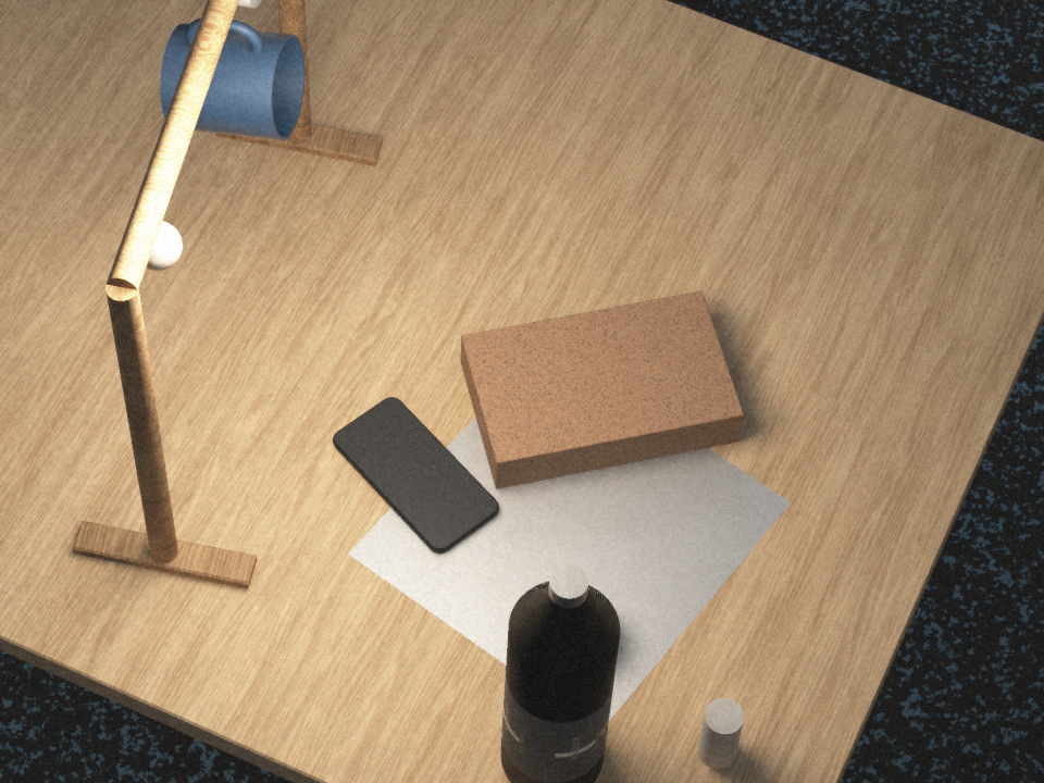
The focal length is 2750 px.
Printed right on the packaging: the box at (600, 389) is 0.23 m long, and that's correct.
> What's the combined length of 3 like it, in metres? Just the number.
0.69
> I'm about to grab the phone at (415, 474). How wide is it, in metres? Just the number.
0.07
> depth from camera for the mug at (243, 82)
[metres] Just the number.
2.24
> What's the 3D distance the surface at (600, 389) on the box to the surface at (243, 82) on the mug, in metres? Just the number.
0.44
